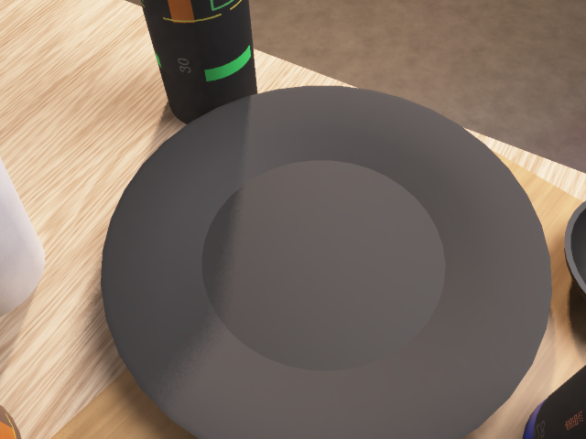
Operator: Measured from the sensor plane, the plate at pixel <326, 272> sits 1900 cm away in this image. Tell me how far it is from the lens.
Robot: Roughly 29.5 cm. The 1900 cm figure must have the wrong number or unit.
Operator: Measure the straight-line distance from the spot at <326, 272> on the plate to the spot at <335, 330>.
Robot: 3.3 cm
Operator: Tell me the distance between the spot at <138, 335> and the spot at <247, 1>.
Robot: 19.1 cm
